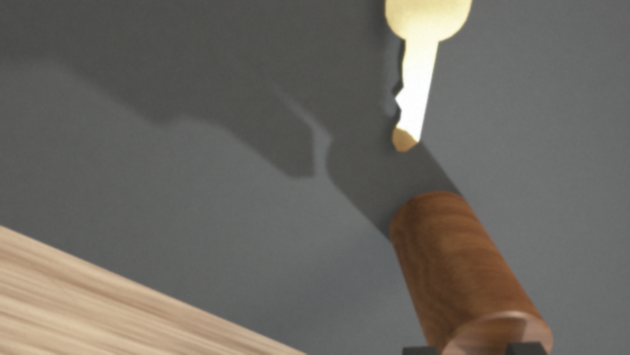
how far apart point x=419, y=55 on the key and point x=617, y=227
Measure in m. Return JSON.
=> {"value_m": 0.1}
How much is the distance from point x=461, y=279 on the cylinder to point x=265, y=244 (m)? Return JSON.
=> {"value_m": 0.066}
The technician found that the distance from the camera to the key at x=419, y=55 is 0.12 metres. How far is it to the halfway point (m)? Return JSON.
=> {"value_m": 0.06}
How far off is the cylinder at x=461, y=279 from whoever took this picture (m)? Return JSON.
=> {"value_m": 0.111}
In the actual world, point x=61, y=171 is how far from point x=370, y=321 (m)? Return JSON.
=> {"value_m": 0.114}
